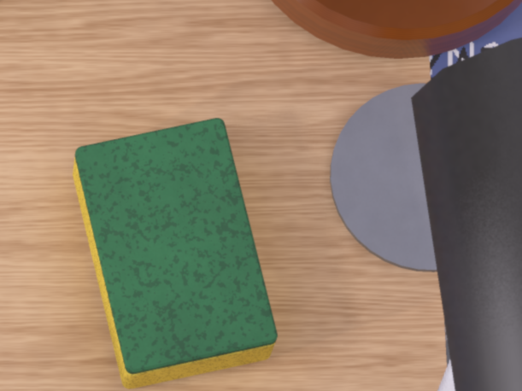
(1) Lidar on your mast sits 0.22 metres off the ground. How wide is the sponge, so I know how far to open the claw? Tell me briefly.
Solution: Approximately 0.07 metres.
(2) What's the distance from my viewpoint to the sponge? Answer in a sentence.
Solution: It's roughly 1.48 metres from the lens.
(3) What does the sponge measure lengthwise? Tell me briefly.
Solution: Roughly 0.11 metres at its longest.
